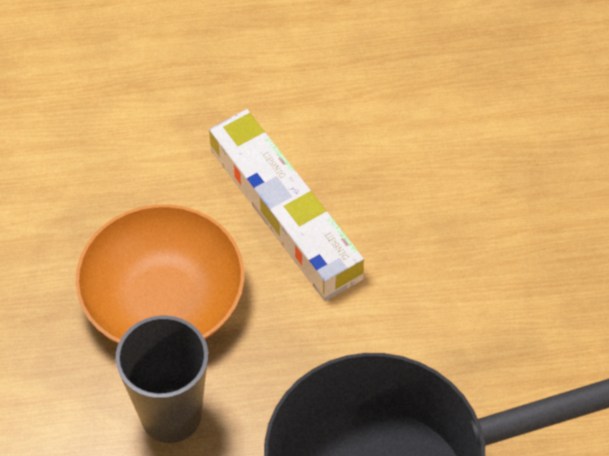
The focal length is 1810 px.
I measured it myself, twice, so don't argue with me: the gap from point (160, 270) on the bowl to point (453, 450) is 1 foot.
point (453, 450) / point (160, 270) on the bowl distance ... 1 foot.
